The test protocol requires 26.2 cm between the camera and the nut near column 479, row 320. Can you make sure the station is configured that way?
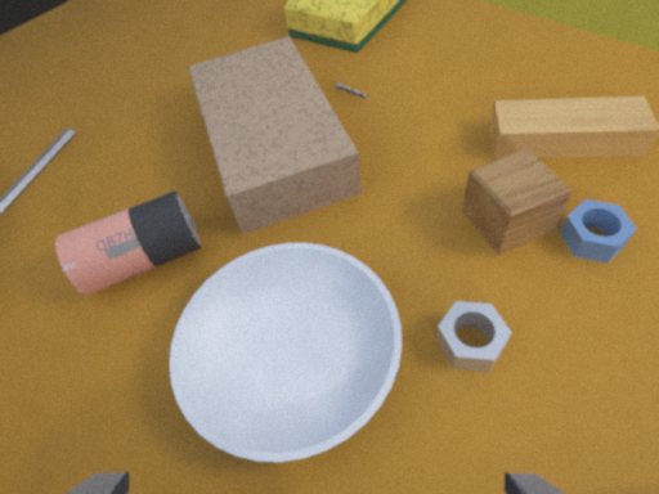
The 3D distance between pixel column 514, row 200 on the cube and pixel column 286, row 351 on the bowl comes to 12.3 cm.
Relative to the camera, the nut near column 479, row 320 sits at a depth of 20.4 cm.
